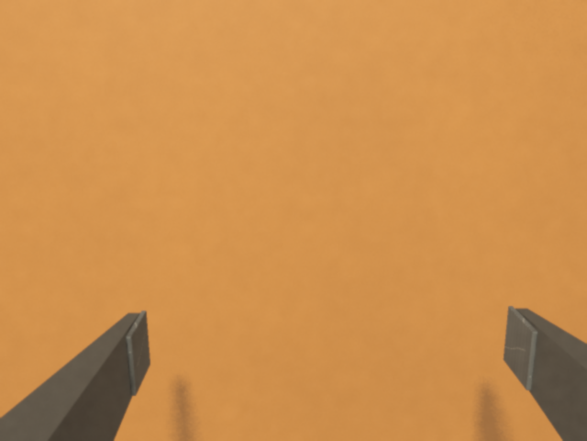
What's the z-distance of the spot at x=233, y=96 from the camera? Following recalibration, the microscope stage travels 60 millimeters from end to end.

155 millimeters

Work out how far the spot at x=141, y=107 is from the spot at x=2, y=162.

42 millimeters

